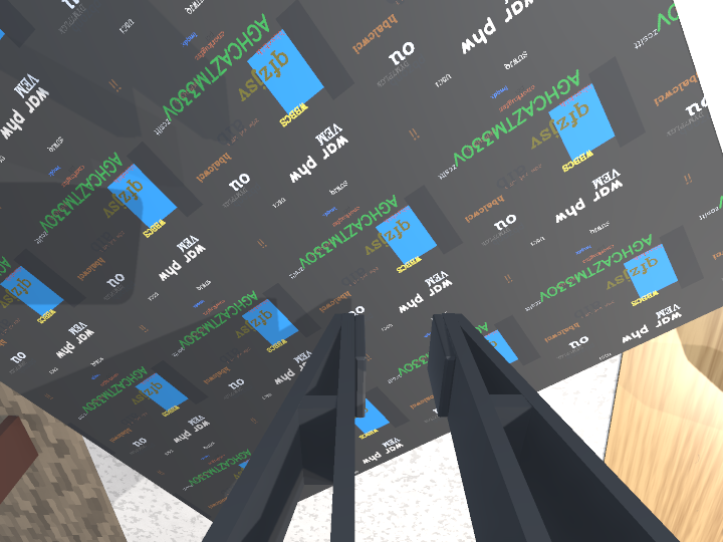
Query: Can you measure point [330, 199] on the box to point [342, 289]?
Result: 3.1 cm
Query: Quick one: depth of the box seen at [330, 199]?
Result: 12.5 cm
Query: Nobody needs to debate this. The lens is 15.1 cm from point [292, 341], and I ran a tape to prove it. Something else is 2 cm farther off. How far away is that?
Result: 17.1 cm
